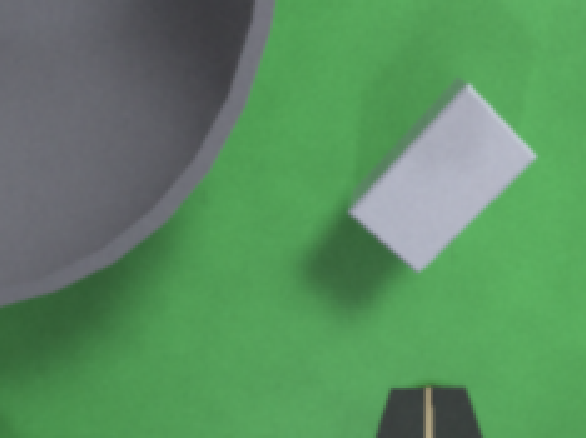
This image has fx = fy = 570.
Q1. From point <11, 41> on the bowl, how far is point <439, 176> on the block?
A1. Roughly 98 millimeters in a straight line.

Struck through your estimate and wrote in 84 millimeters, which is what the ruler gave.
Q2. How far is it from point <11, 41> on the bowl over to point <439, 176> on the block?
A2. Using the given value, 84 millimeters.

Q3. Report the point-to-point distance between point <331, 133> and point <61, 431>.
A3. It comes to 105 millimeters.

